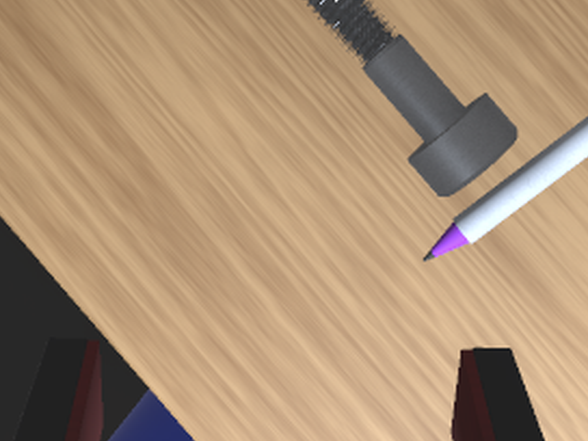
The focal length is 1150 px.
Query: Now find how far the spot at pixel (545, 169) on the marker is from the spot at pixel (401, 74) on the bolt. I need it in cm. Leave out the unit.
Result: 6.6
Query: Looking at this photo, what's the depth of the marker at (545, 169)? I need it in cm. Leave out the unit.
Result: 42.7
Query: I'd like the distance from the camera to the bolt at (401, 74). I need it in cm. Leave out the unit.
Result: 41.1
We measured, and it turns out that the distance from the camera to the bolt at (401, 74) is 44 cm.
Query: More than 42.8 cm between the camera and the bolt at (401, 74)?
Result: yes
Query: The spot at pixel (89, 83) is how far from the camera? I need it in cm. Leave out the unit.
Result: 48.8
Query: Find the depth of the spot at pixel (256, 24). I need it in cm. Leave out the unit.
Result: 47.4
